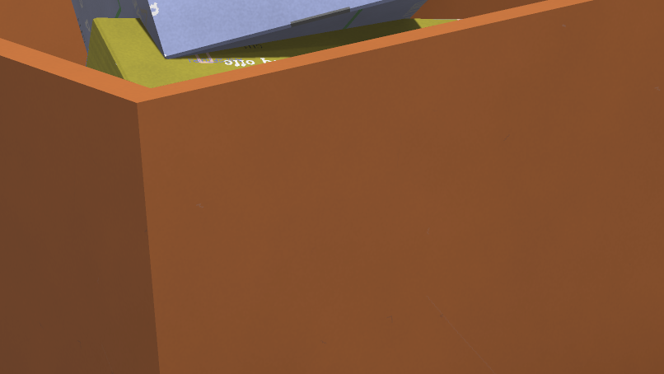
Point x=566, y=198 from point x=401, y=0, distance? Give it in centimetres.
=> 8.5 cm
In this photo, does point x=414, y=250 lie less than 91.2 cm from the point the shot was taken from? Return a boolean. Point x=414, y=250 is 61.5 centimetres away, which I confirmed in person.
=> true
